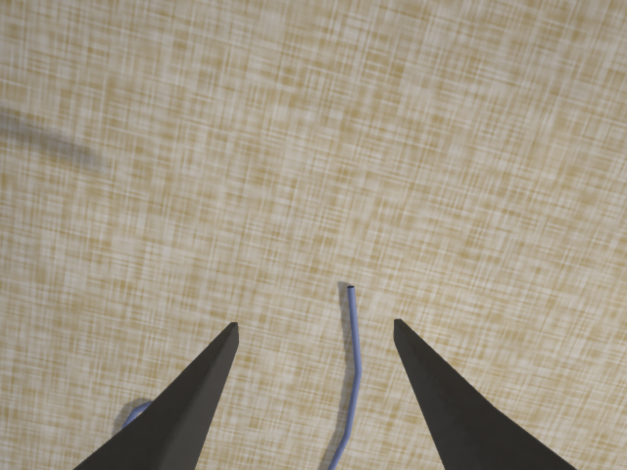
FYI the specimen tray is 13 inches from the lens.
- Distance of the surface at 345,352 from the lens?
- Approx. 9.3 inches
